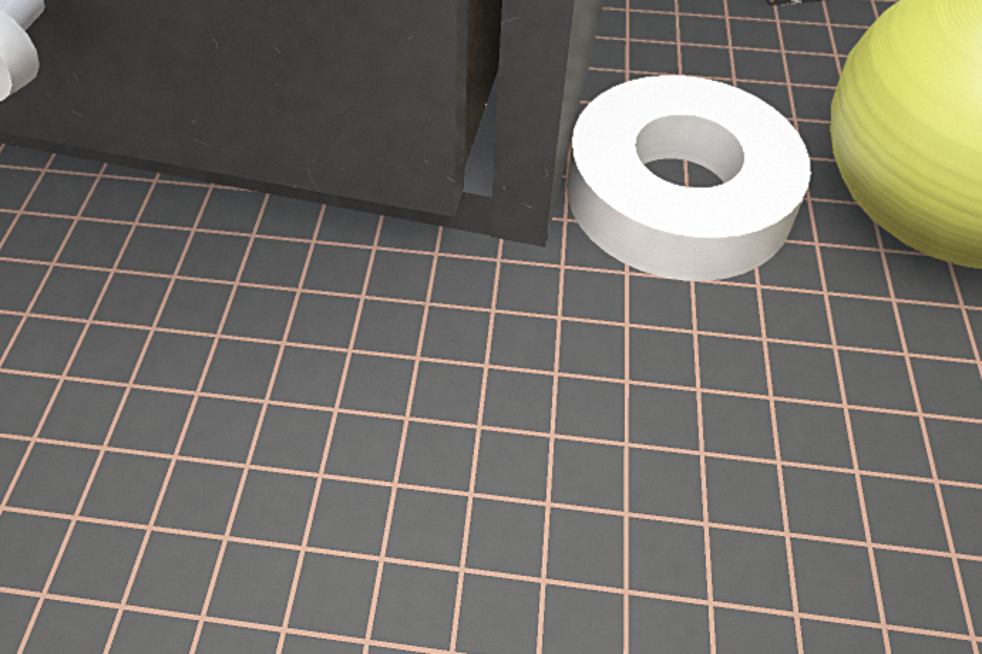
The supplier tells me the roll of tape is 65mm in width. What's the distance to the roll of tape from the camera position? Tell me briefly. 266mm.
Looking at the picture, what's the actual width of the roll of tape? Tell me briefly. 65mm wide.
